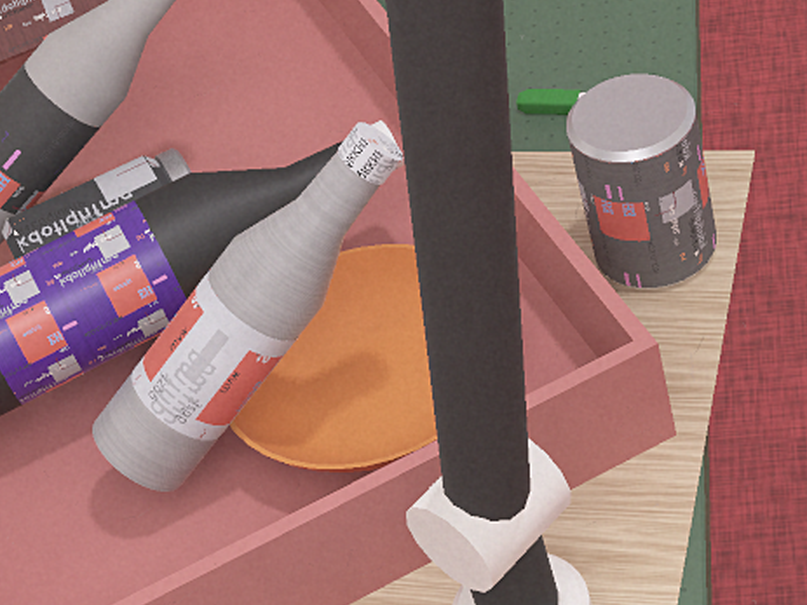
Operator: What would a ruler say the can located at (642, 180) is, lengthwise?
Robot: around 126 mm
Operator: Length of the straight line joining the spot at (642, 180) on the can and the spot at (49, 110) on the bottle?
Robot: around 363 mm
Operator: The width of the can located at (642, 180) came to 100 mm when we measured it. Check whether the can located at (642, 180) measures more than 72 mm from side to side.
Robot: yes
